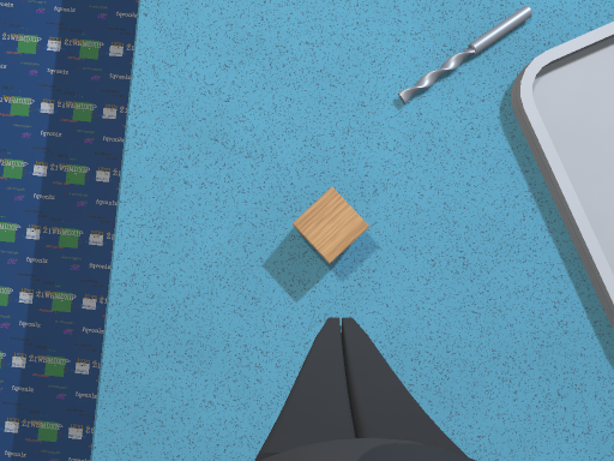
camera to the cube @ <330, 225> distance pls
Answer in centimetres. 25 cm
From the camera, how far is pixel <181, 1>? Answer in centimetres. 28.5 cm
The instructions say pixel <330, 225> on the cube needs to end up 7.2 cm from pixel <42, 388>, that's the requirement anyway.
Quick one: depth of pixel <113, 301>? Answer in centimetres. 28 cm
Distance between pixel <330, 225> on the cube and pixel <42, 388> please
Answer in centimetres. 112.3 cm
